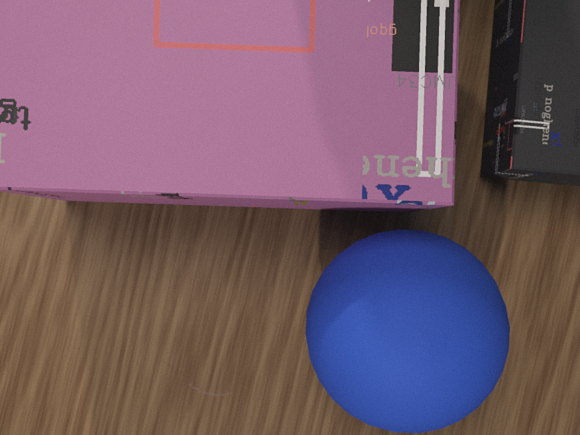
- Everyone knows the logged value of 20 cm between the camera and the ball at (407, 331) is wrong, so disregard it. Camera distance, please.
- 21 cm
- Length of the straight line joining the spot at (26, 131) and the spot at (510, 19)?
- 17 cm
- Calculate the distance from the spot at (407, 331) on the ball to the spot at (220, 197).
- 7 cm
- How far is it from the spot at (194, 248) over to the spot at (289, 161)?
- 9 cm
